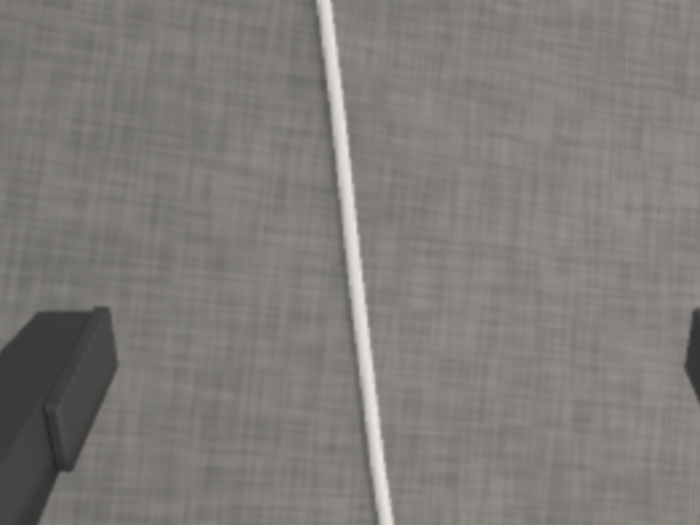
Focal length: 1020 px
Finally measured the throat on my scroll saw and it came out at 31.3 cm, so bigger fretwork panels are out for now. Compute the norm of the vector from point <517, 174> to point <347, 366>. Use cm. 8.4 cm
